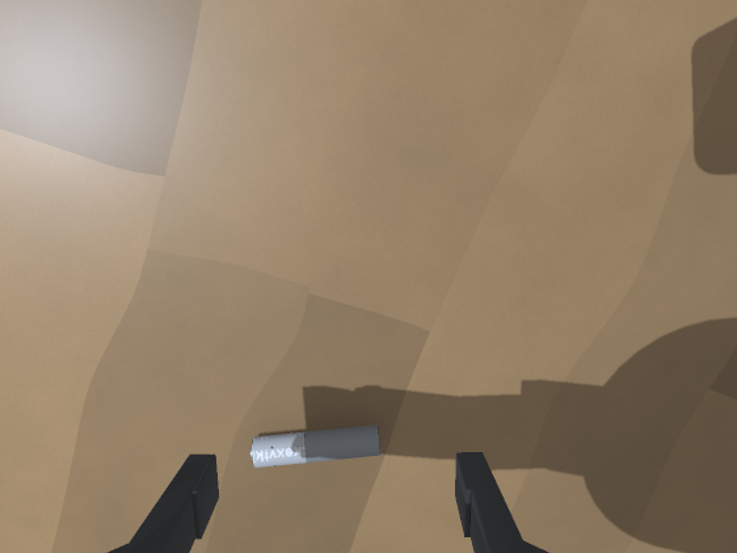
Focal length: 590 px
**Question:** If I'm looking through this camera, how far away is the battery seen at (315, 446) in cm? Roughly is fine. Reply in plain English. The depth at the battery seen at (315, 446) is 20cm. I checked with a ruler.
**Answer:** 20cm, going by the figure you gave.

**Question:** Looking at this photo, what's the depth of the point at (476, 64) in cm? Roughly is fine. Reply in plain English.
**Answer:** It's 18cm away.

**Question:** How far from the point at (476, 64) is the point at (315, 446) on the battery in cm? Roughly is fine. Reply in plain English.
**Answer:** Straight line: 13cm.

